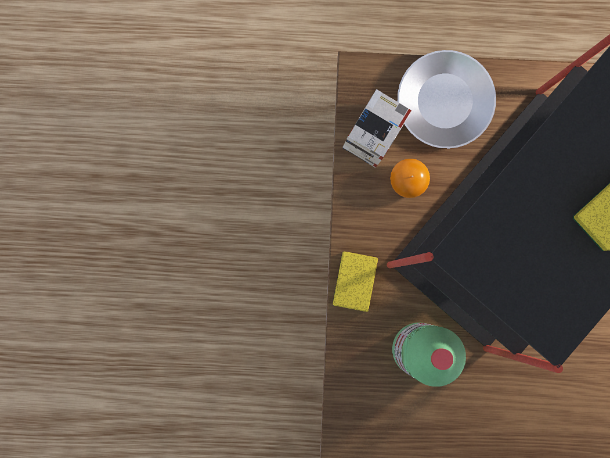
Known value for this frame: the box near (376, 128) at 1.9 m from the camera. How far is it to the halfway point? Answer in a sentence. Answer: It works out to 0.95 m.
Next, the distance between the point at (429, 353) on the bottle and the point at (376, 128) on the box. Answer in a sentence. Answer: Measured point to point, the point at (429, 353) on the bottle and the point at (376, 128) on the box are 0.34 m apart.
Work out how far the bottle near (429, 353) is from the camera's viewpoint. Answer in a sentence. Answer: Seen from the camera, the bottle near (429, 353) lies at a depth of 1.78 m.
